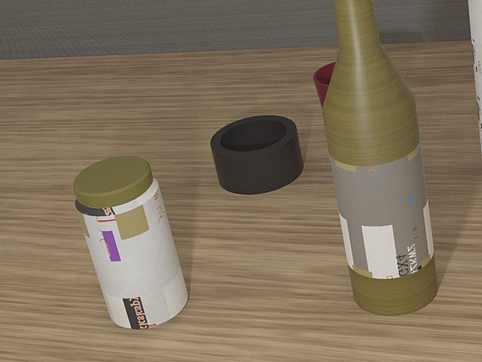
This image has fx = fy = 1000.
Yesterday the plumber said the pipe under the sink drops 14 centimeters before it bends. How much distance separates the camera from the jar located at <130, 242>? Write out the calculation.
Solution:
Real size ≈ 7.4 cm
Edges: (91, 255), (170, 230)
Apparent size = √((170 − 91)² + (255 − 230)²) = 83 px
Distance = focal length × real size ÷ apparent size = 1000 × 7.4 ÷ 83 = 89.2 cm
